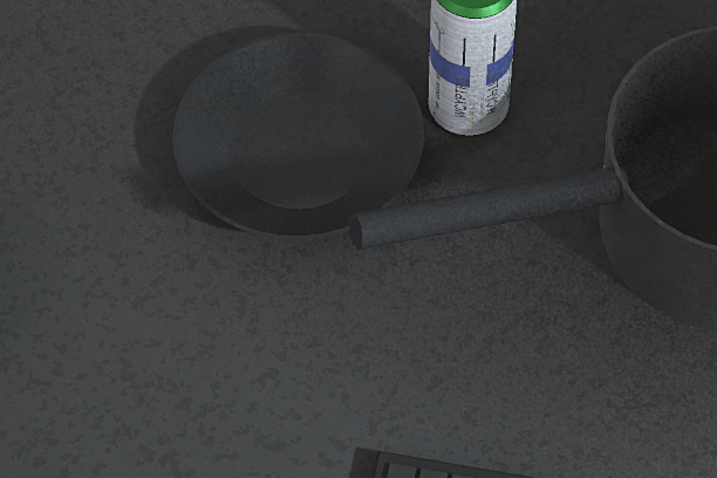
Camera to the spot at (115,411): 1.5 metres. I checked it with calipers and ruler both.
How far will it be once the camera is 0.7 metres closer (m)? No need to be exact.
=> 0.8 metres
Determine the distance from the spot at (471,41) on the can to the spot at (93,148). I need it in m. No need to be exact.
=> Around 0.3 metres
